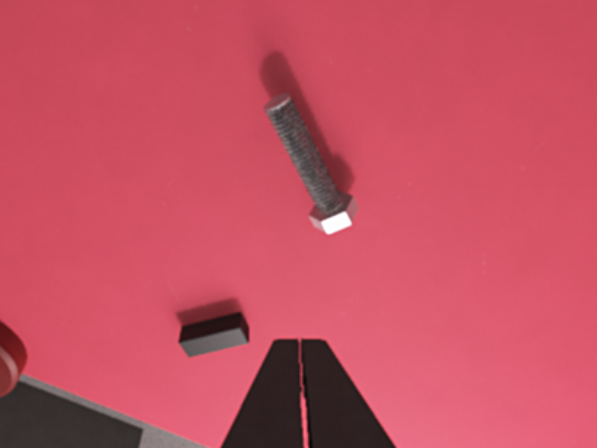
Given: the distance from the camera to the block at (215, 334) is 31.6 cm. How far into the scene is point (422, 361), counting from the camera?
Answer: Point (422, 361) sits 37 cm from the camera.
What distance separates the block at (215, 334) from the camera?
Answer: The range from the camera to the block at (215, 334) is 31.6 cm.
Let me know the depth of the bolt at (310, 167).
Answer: The camera depth at the bolt at (310, 167) is 24.4 cm.
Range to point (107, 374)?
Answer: The depth of point (107, 374) is 35.9 cm.
